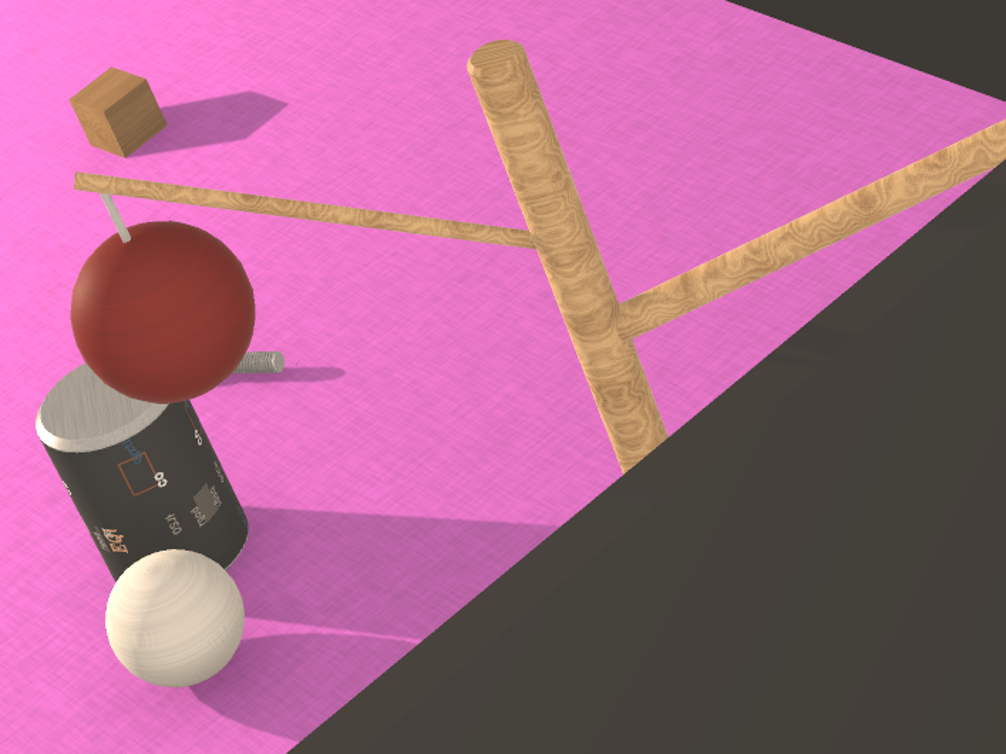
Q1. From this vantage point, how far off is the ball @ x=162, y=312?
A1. 1149 mm

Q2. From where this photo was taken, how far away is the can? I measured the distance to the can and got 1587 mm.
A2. 1587 mm

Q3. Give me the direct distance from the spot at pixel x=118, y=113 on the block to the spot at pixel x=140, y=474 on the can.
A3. 444 mm

